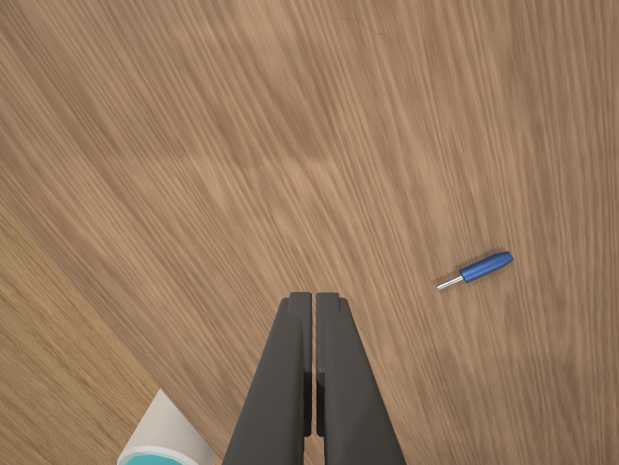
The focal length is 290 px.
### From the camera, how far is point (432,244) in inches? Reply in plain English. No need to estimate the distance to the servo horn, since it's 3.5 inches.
It's about 7.5 inches away.

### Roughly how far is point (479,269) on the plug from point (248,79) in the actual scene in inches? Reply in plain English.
I get 7 inches.

